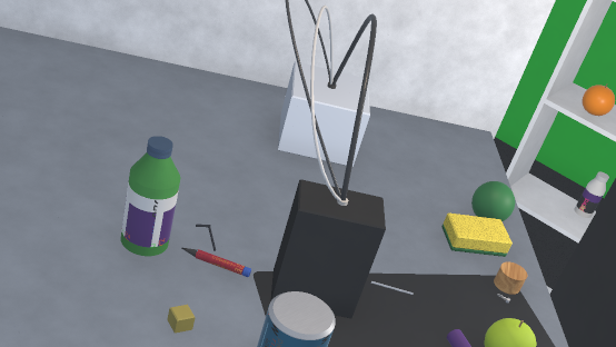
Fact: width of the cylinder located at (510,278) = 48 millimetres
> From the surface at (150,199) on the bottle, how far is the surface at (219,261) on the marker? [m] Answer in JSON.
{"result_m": 0.158}
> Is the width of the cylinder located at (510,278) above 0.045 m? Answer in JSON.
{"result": true}
